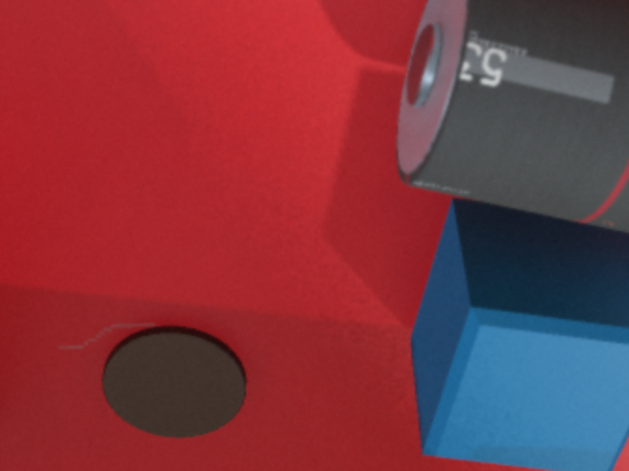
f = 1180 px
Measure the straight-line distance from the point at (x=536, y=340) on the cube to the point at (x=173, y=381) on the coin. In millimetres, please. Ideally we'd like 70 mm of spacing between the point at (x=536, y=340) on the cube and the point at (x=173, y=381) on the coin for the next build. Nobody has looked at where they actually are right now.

The distance from the point at (x=536, y=340) on the cube to the point at (x=173, y=381) on the coin is 58 mm.

